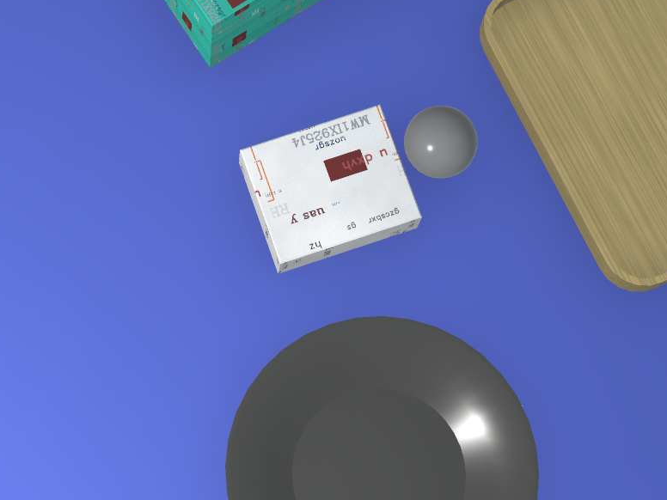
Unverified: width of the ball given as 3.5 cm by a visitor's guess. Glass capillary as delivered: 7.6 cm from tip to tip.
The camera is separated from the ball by 116.9 cm.
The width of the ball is 3.9 cm.
